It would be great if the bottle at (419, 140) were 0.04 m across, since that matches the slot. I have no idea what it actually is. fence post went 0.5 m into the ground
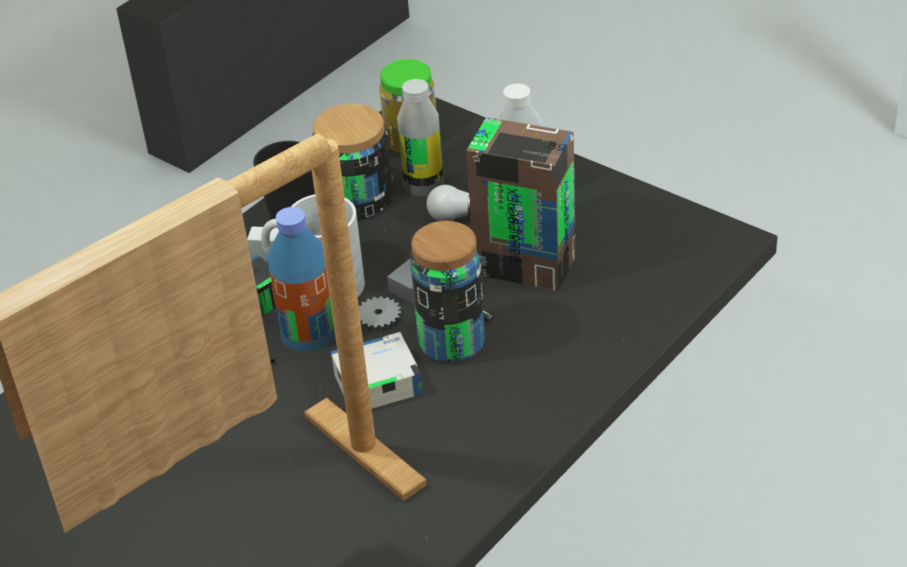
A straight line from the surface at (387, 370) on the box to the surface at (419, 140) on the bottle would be 0.34 m long.
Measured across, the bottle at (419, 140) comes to 0.05 m.
